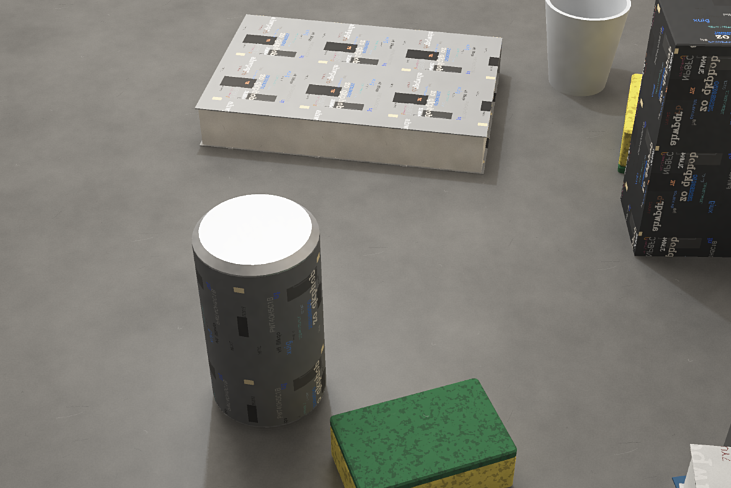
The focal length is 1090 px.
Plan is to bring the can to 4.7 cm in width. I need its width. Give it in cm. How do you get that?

Distance ~ 58.3 cm
Endpoints: (201, 313), (322, 308)
Apparent span = sqrt((322 - 201)**2 + (313 - 308)**2) = 121 px
Physical span = distance * apparent span / focal length = 58.3 * 121 / 1090 = 6.5 cm
